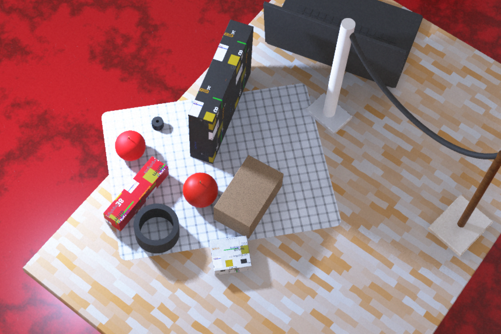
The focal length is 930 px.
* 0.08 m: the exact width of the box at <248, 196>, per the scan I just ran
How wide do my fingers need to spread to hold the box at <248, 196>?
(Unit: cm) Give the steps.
Real span ≈ 8.0 cm (given)
So the width is 8.0 cm.
